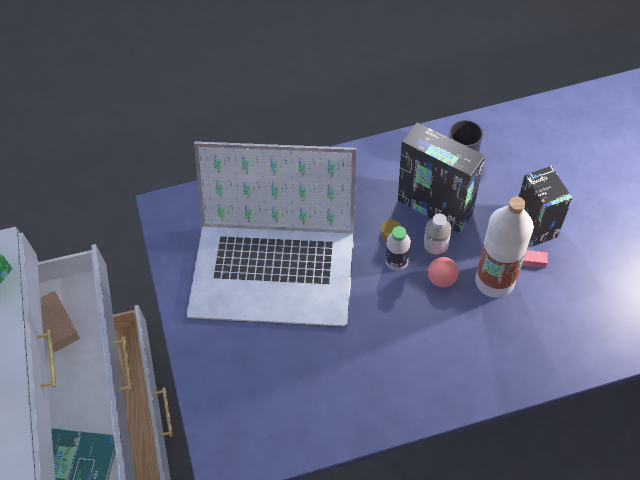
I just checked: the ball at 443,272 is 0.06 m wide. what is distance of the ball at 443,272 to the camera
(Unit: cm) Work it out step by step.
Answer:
Physical size: about 6.0 cm, as given
Edge pixels: (428, 272), (457, 272)
Size in the image = 457 - 428 = 29 px
Focal length: about 850 px
Distance = focal length * physical size / size in the image = 850 * 6.0 / 29 = 175.9 cm
